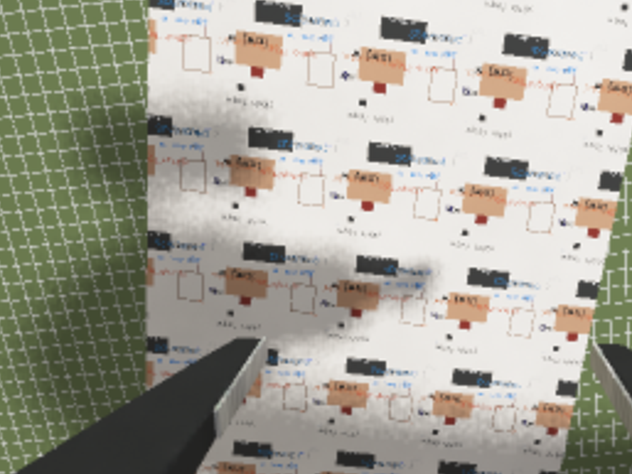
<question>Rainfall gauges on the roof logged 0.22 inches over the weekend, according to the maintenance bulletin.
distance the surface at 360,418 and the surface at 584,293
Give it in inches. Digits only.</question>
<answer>5</answer>
